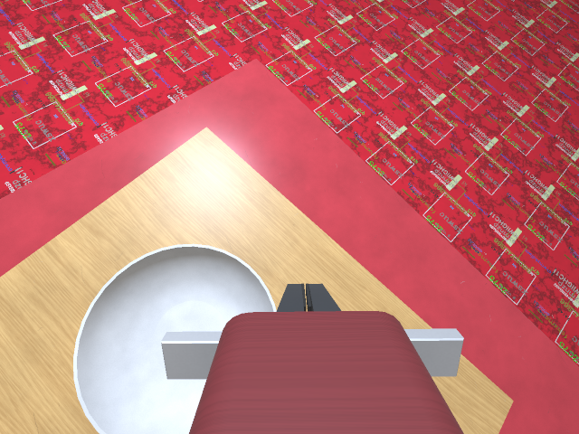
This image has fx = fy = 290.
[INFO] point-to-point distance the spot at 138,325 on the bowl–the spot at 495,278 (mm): 1286
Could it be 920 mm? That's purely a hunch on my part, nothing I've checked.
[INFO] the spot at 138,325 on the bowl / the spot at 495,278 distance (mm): 1286
